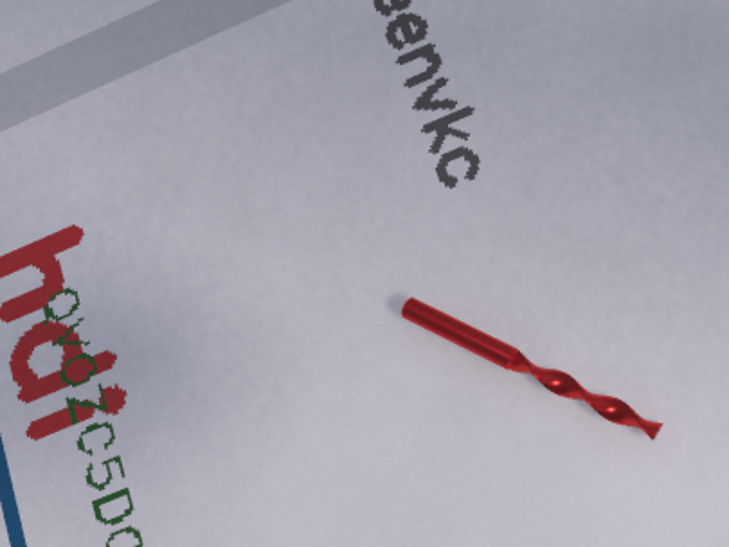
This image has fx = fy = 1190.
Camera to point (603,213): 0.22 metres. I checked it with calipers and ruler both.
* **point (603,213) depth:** 0.22 metres.
